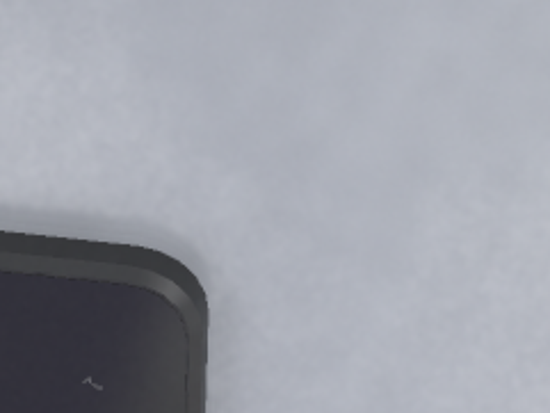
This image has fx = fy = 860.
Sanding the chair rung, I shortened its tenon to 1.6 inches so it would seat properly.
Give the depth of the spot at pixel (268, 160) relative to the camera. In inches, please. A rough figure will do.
5 inches

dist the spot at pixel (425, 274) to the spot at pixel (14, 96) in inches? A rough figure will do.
2 inches

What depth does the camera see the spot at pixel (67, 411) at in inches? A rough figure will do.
5 inches

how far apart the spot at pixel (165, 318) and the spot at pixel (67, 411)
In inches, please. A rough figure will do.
1 inch

